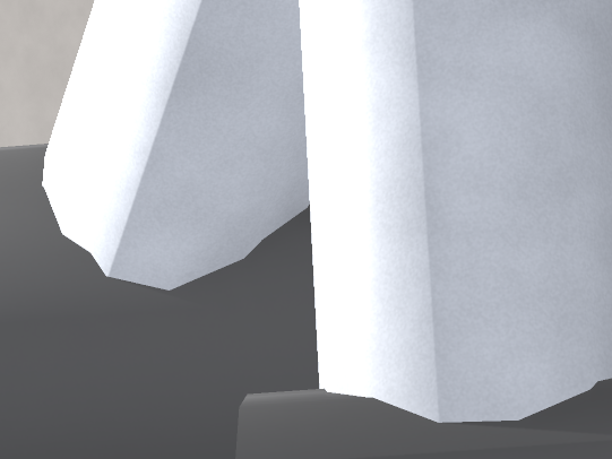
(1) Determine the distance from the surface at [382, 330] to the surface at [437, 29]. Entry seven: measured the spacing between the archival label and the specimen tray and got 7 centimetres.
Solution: About 7 centimetres
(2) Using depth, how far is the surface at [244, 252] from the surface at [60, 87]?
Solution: About 433 centimetres
